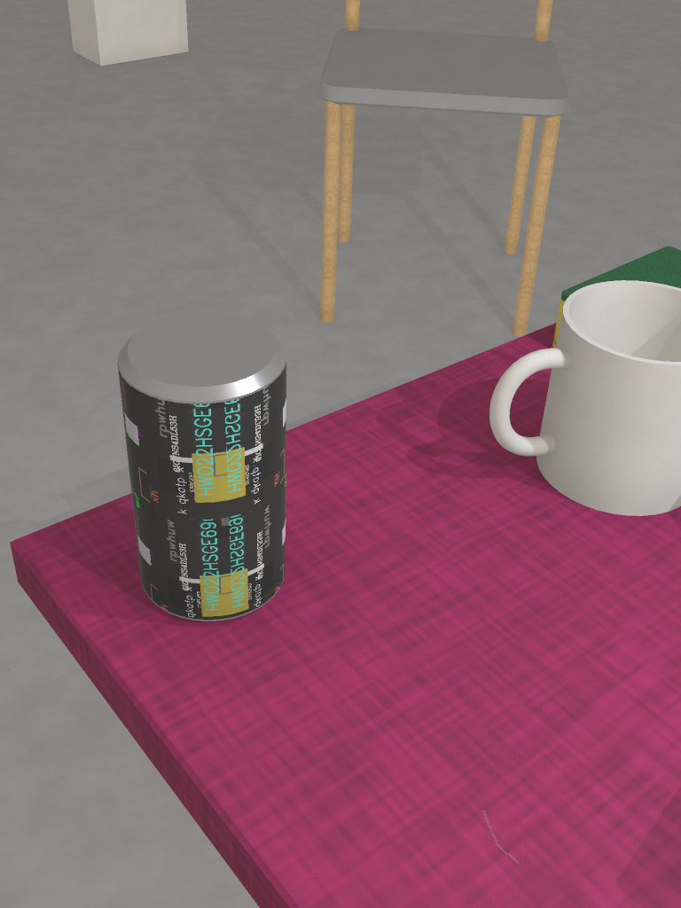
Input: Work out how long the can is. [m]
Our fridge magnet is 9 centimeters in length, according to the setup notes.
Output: It comes to about 0.132m.
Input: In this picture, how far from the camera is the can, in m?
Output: About 0.397m from the camera.
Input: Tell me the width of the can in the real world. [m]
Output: Around 0.063m, I'd say.
